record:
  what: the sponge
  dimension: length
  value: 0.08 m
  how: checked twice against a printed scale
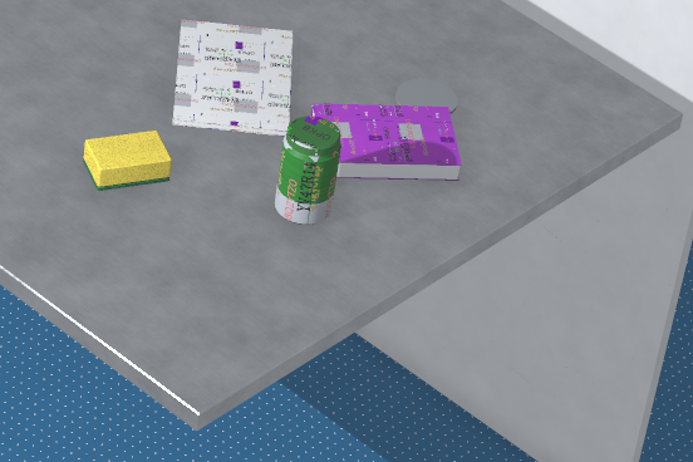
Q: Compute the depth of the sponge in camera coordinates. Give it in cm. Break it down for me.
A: Real span ≈ 8.0 cm (from the question)
Edge pixels: (85, 166), (168, 154)
Span in the image = √((168 - 85)² + (166 - 154)²) = 84 px
Focal length ≈ 3360 px
Depth = focal length × real span / span in the image = 3360 × 8.0 / 84 = 320.0 cm
